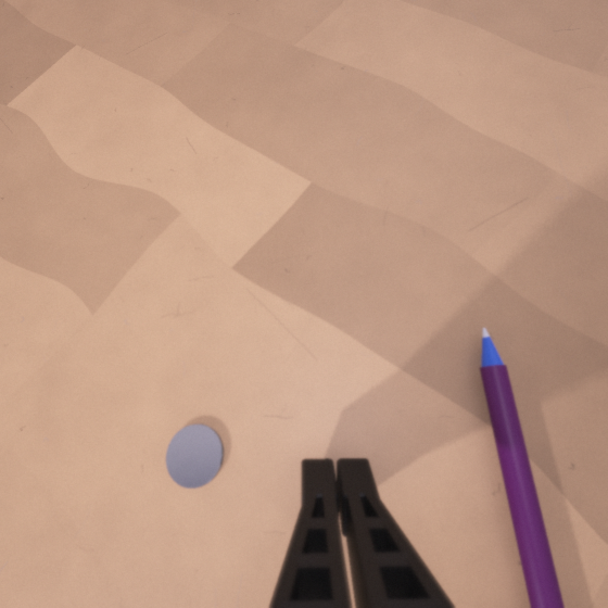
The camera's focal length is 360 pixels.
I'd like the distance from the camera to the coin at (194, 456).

12 cm.

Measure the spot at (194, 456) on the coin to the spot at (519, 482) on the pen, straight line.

9.9 cm.

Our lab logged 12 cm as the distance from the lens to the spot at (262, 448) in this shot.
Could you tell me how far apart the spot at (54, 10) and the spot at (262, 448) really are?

29.3 cm.

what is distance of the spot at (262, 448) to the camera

12 cm.

